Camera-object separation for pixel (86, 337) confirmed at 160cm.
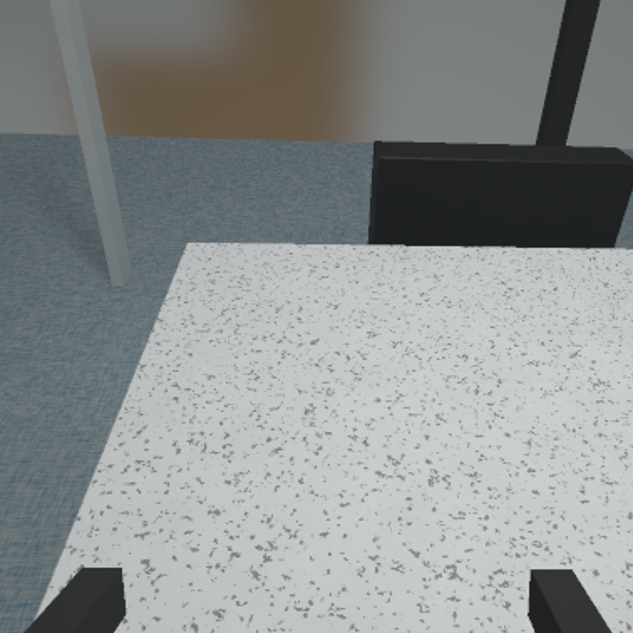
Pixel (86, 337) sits 160cm from the camera.
